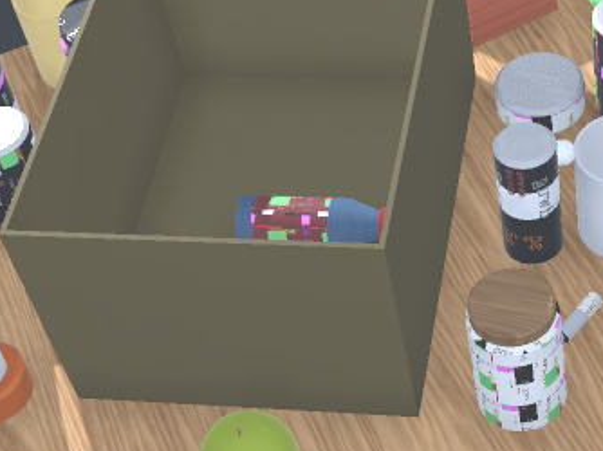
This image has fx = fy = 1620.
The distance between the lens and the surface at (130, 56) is 1.5 meters.
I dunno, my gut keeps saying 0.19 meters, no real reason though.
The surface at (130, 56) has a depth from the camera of 1.5 meters.
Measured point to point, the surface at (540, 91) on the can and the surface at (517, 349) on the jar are 0.37 meters apart.
